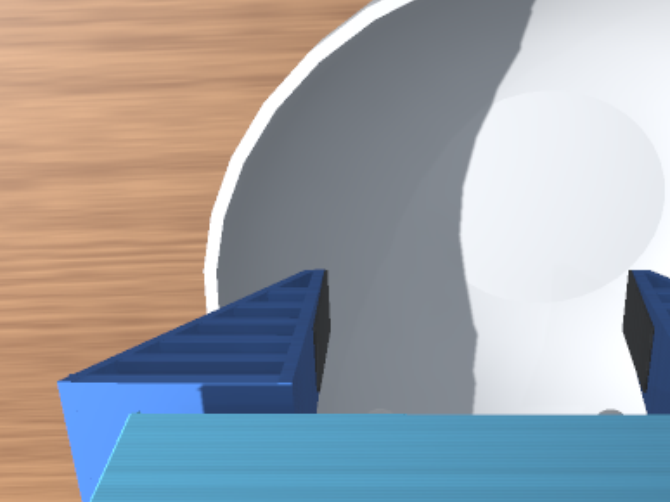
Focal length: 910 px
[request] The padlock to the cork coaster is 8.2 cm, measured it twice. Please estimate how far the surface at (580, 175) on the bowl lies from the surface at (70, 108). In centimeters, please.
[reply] 15 cm.
